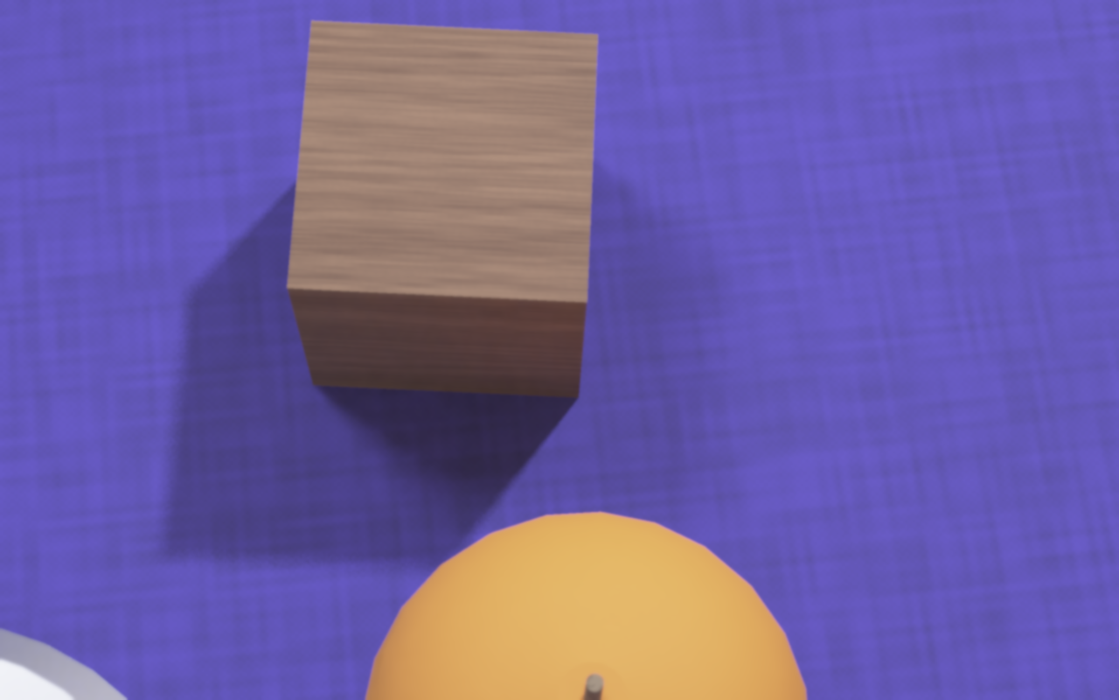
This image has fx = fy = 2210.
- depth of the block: 0.35 m
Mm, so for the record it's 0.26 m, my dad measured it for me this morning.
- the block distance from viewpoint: 0.26 m
